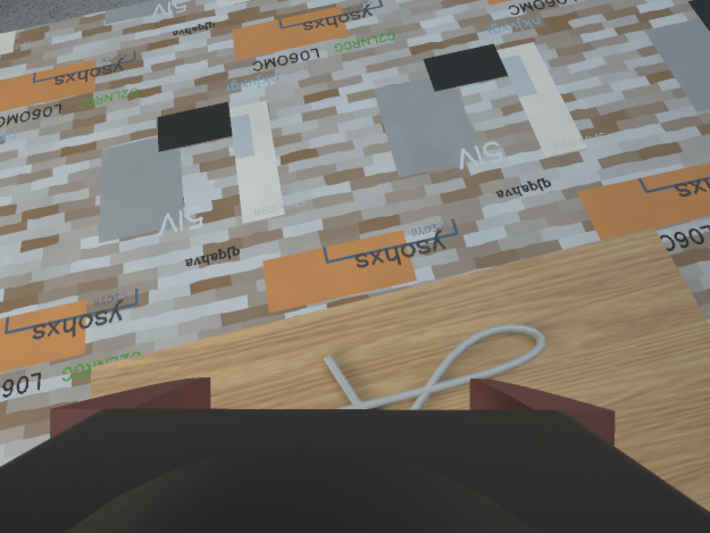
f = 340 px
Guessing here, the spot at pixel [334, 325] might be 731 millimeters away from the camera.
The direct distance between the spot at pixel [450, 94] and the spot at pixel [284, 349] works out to 236 millimeters.
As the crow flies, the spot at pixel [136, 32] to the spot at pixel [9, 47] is 126 millimeters.
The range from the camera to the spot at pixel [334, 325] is 224 millimeters.
